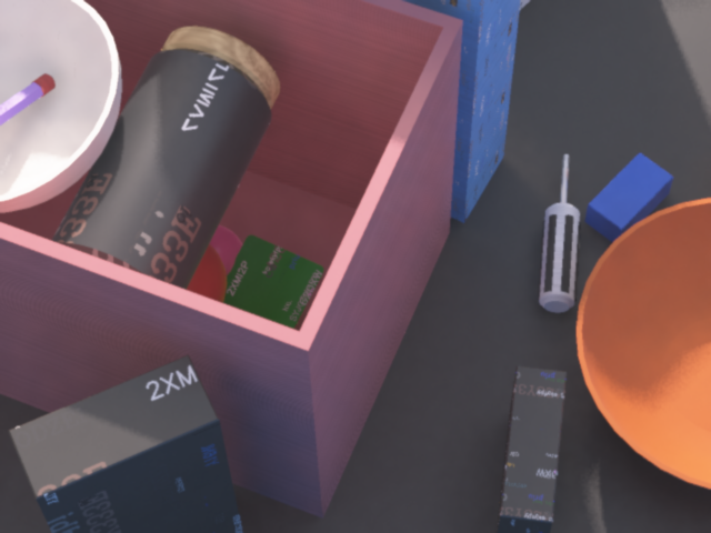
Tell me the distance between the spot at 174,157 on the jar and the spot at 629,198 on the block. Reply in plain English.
The distance is about 30.9 centimeters.

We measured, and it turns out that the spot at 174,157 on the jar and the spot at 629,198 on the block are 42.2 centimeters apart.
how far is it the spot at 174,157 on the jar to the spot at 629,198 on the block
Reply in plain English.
Straight line: 42.2 centimeters.

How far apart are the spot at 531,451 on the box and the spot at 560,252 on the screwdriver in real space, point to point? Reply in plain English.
I get 21.3 centimeters.

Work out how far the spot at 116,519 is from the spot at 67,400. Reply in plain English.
19.8 centimeters

